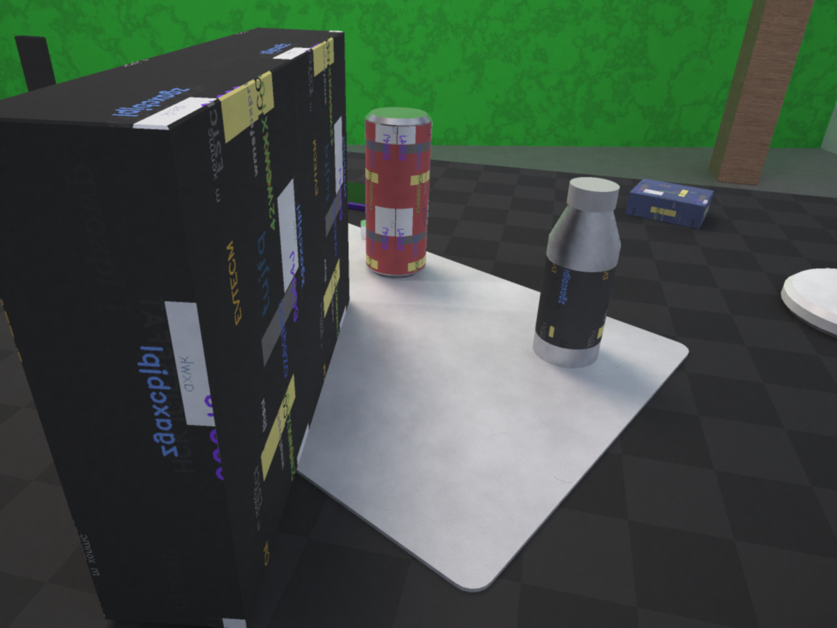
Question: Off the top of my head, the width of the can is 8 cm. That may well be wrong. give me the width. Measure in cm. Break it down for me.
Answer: Distance from the camera ≈ 50.4 cm
Edge pixels: (365, 192), (428, 192)
Apparent size = 428 − 365 = 63 px
Focal length ≈ 620 px
Actual size = distance from the camera × apparent size ÷ focal length = 50.4 × 63 ÷ 620 = 5.1 cm
